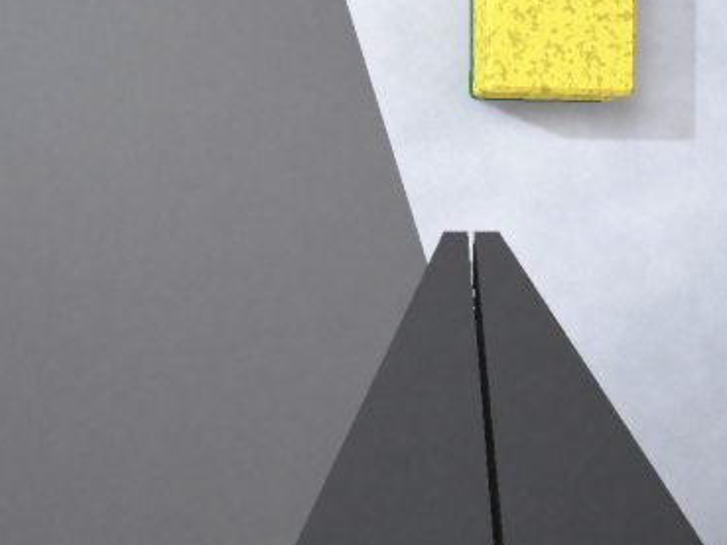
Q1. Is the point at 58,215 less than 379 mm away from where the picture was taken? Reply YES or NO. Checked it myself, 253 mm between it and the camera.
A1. YES

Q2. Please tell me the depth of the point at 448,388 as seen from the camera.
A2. ~94 mm

